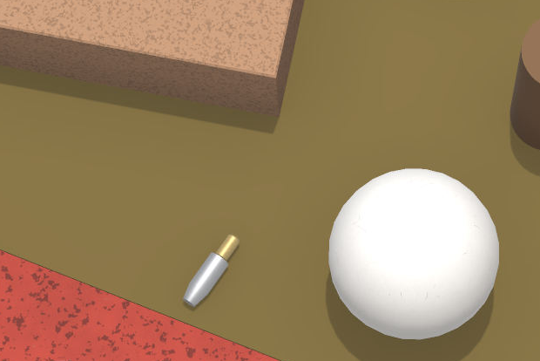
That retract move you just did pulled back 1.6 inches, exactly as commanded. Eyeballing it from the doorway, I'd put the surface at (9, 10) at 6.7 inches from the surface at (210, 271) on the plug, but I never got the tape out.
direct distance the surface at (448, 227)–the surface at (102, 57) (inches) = 6.3
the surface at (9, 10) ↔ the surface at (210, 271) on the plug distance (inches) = 5.1
